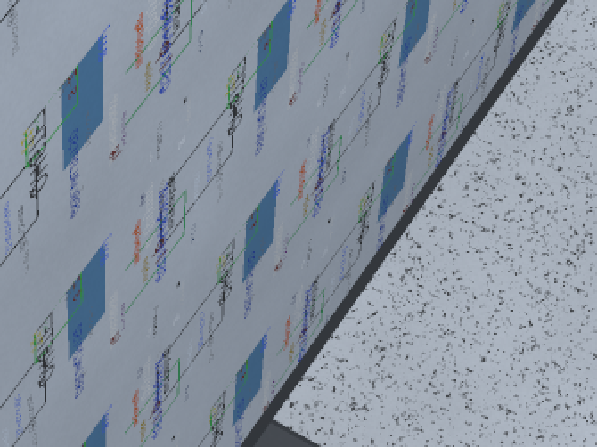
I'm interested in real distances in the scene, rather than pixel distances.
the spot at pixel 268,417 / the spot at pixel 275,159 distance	9.8 cm
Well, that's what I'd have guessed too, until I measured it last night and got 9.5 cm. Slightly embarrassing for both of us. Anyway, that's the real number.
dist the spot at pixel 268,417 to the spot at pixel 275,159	9.5 cm
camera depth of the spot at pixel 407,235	69.5 cm
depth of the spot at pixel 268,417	56.8 cm
